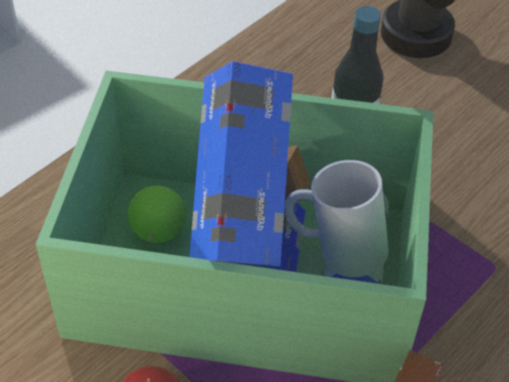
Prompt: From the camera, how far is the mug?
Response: 93.6 cm

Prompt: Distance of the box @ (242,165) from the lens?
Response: 88.4 cm

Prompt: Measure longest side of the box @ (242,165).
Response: 19.7 cm

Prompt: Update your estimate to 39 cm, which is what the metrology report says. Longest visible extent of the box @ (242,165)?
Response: 39 cm

